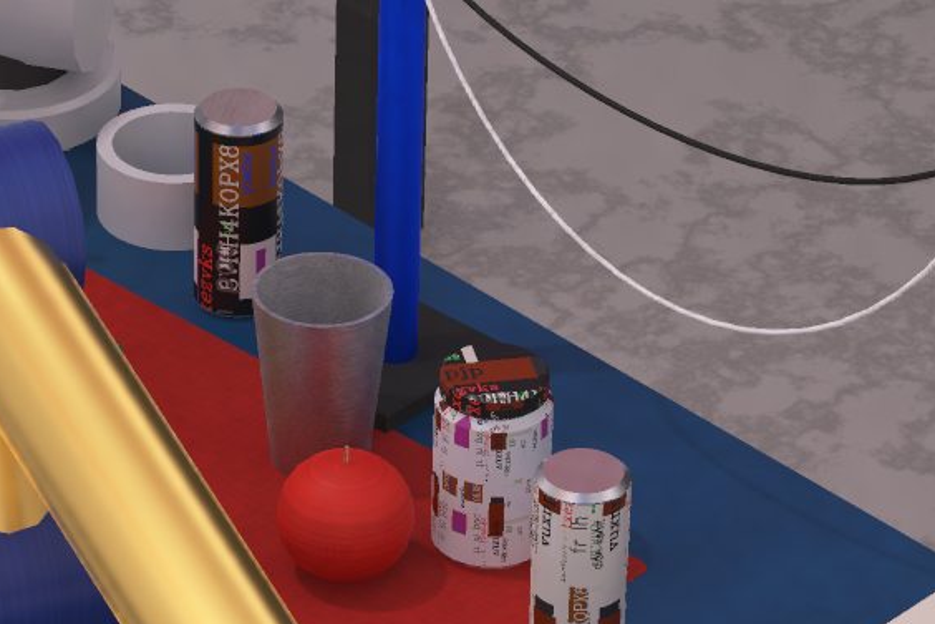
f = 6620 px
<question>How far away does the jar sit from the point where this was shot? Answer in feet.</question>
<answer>12.2 ft.</answer>
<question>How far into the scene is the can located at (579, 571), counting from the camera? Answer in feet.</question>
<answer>11.9 ft.</answer>
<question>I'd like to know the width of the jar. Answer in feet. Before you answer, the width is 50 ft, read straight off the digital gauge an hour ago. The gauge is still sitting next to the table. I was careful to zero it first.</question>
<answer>Roughly 0.2 ft. The 50 ft figure must have the wrong number or unit.</answer>
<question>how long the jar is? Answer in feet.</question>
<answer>0.4 ft.</answer>
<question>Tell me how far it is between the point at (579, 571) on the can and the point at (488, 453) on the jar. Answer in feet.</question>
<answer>0.4 ft.</answer>
